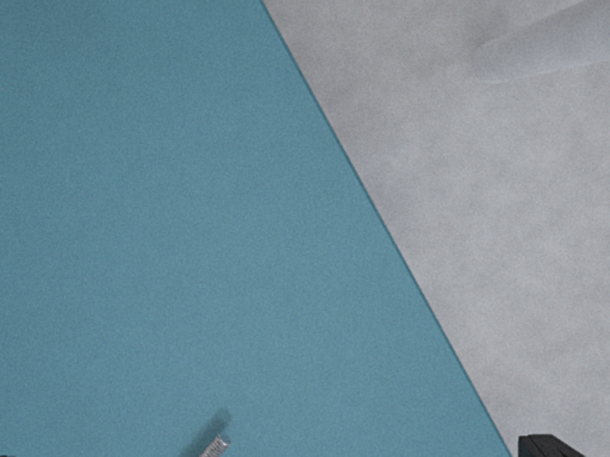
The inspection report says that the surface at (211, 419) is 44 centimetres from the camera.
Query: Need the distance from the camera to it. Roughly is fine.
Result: 44 centimetres
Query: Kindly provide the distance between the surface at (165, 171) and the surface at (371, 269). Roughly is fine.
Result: approx. 17 centimetres
